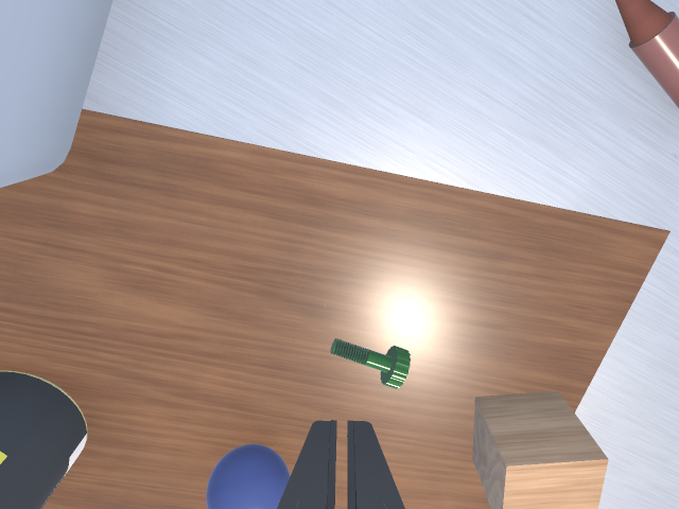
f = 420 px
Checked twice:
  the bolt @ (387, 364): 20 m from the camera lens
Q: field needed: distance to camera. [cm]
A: 20 m can't be right. It looks like about 19.8 cm.
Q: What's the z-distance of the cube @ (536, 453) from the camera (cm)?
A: 18.6 cm
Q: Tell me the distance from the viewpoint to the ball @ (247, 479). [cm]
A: 20 cm
